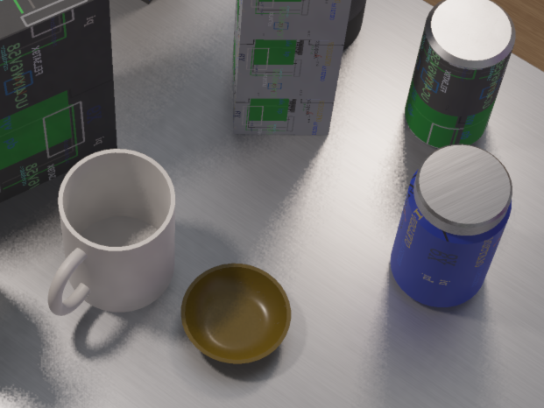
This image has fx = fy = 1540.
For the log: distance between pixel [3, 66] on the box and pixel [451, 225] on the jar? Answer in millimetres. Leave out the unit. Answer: 320
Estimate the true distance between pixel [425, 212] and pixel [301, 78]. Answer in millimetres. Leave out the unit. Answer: 159
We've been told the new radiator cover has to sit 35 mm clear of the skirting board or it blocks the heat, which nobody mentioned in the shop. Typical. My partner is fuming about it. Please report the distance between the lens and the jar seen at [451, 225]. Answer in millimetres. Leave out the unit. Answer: 1046
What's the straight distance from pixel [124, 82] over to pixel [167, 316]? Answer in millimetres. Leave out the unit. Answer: 209
